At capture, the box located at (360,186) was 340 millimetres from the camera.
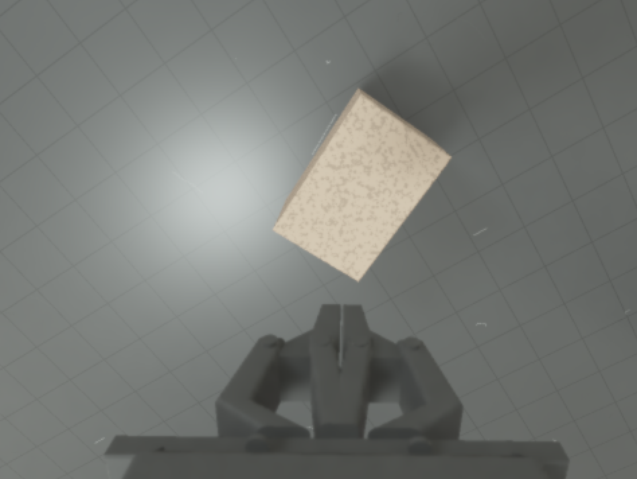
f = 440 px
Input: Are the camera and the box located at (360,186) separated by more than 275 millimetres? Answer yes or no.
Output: yes
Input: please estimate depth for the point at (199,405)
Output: The range from the camera to the point at (199,405) is 542 millimetres.
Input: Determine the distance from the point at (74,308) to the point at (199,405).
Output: Measured point to point, the point at (74,308) and the point at (199,405) are 178 millimetres apart.
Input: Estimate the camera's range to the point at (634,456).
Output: Relative to the camera, the point at (634,456) sits at a depth of 538 millimetres.
